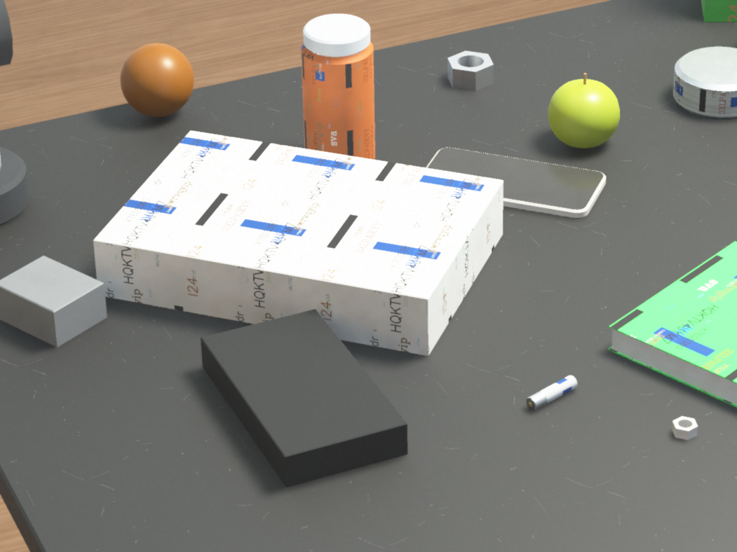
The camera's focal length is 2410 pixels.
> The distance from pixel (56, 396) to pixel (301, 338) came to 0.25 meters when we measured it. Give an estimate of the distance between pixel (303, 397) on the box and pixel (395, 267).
~0.21 meters
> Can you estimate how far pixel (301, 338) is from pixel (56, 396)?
0.25 meters
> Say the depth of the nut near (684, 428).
~2.31 meters
